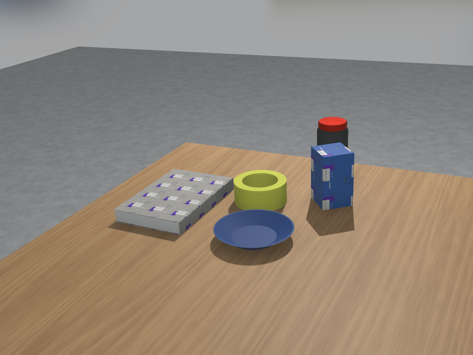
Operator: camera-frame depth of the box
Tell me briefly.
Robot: Estimated at 1178 millimetres.
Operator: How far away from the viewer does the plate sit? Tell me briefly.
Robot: Roughly 1138 millimetres.
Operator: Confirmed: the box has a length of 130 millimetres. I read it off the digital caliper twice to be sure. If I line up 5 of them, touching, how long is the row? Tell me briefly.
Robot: It works out to 650 millimetres.
